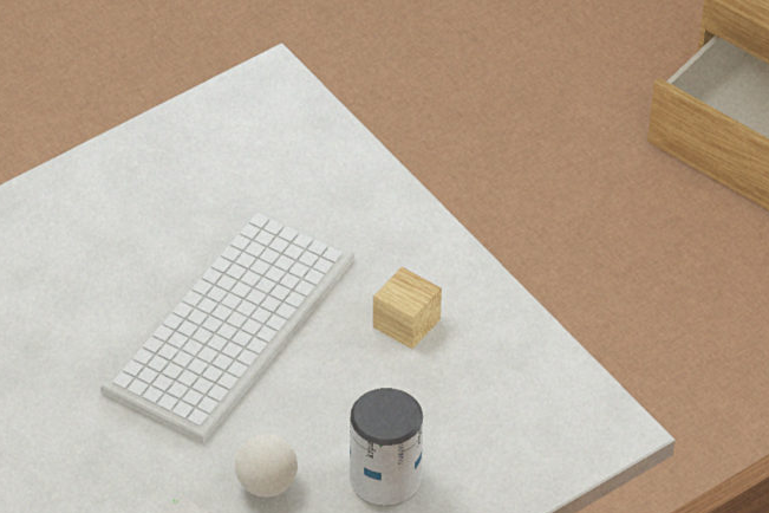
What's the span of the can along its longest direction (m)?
0.12 m
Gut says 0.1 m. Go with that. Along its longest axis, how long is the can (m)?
0.12 m
